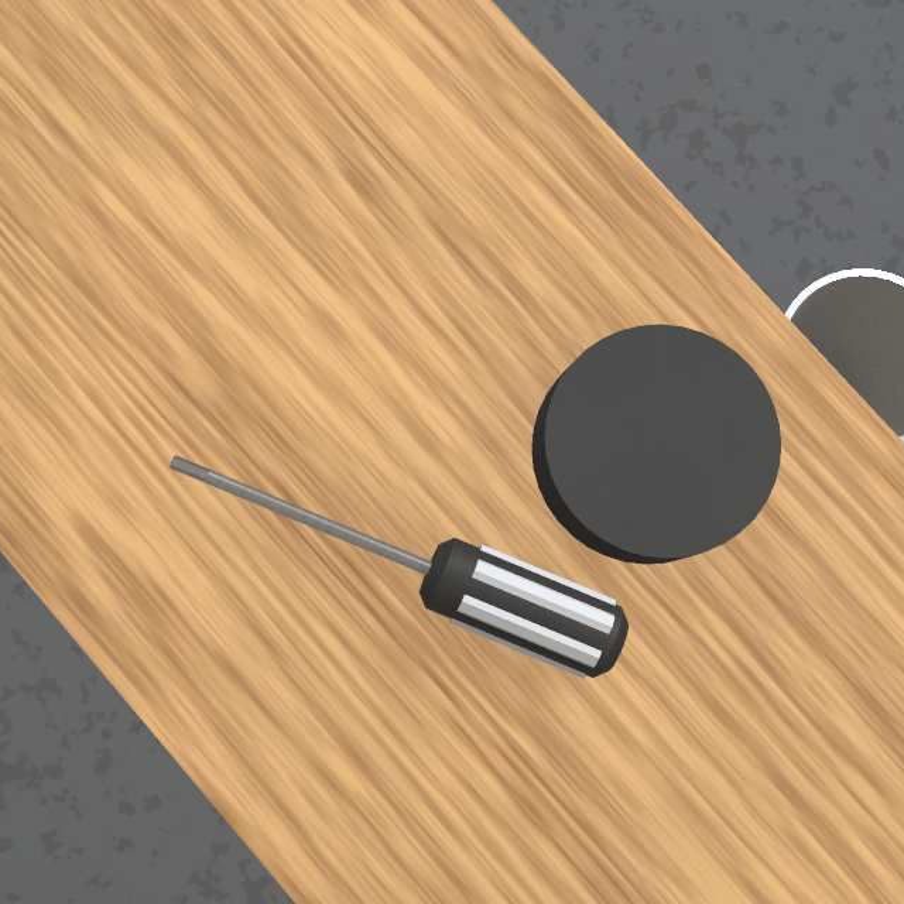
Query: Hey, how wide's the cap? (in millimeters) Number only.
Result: 62
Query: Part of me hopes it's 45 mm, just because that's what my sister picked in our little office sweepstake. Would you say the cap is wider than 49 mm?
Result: Yep.
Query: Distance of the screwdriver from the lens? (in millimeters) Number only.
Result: 383
